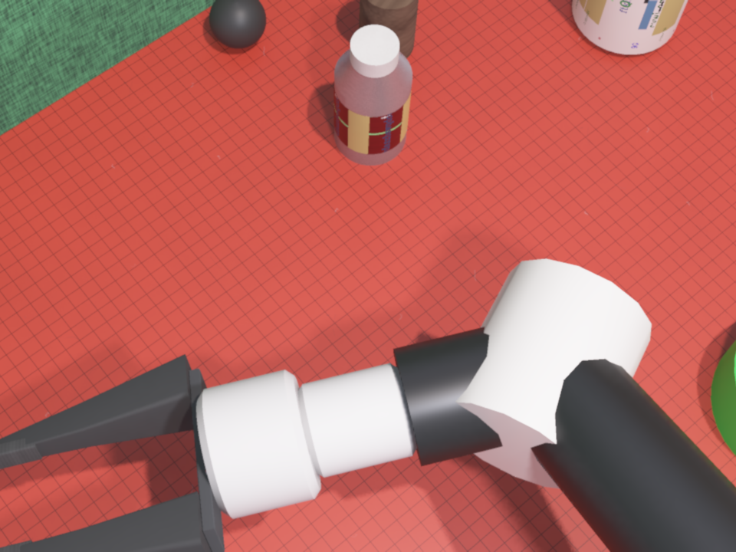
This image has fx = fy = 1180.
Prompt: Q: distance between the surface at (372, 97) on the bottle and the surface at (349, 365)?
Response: approximately 0.167 m

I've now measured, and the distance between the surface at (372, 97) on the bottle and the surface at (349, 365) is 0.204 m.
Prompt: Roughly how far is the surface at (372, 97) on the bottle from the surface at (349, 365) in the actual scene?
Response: 0.204 m

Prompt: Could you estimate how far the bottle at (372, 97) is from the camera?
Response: approximately 0.889 m

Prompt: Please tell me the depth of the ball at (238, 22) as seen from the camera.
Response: approximately 0.979 m

